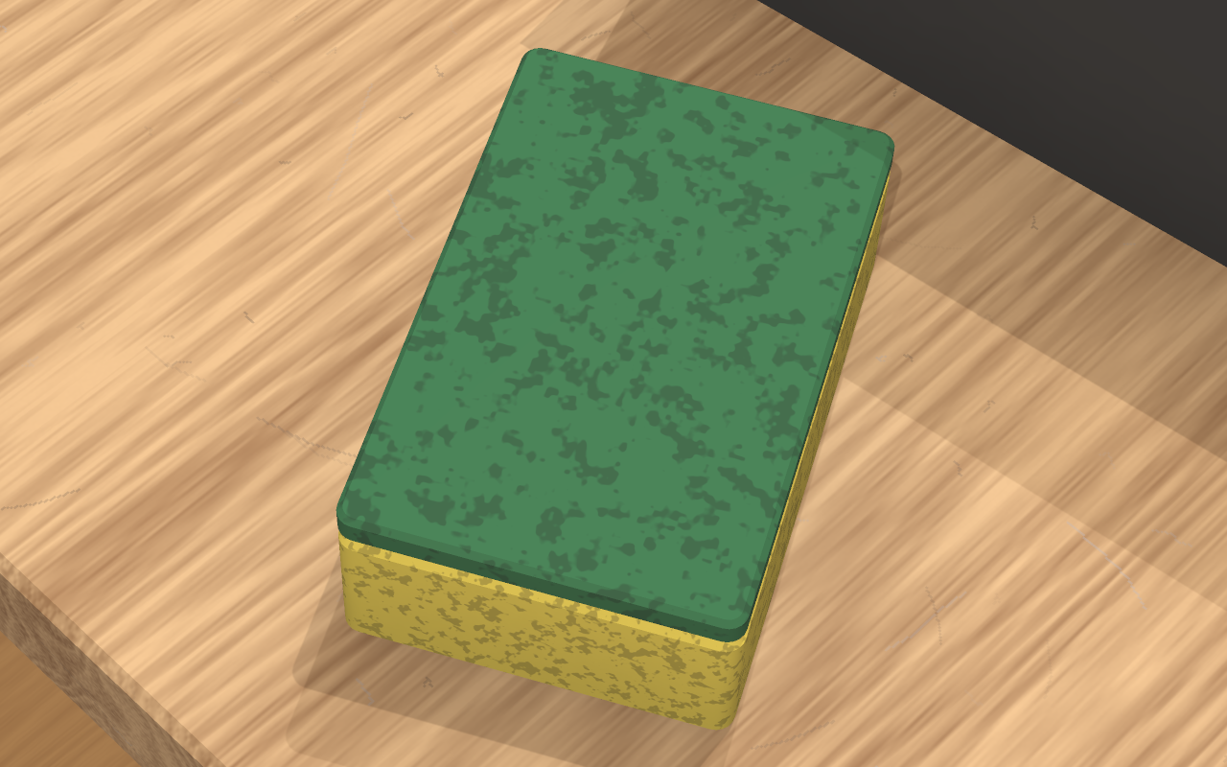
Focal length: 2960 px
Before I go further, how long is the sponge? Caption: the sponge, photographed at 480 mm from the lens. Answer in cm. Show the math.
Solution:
Depth = 48.0 cm, as given
Edge pixels: (516, 674), (697, 86)
Apparent span = √((697 - 516)² + (674 - 86)²) = 615 px
Actual span = depth × apparent span / focal length = 48.0 × 615 / 2960 = 10.0 cm
